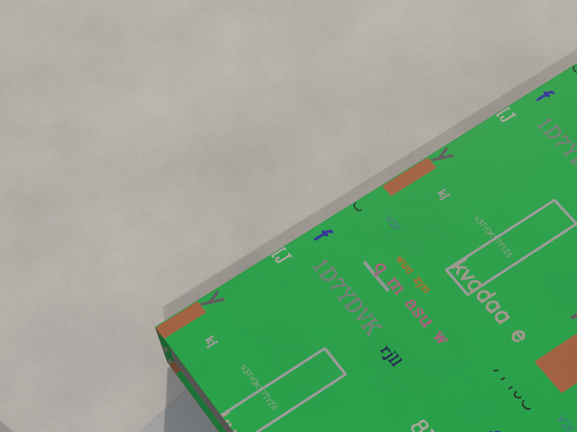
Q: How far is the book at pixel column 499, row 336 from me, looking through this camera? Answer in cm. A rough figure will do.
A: 66
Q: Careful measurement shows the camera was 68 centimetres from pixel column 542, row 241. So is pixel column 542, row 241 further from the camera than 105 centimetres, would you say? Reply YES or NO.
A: NO
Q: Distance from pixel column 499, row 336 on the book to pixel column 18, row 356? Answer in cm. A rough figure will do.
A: 18
